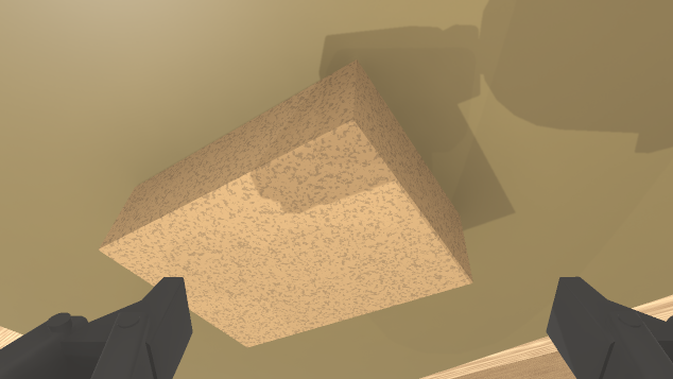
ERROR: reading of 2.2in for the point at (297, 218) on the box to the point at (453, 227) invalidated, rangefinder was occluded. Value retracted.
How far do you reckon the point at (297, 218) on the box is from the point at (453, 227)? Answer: 2.6in.
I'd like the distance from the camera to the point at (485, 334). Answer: 10.5in.
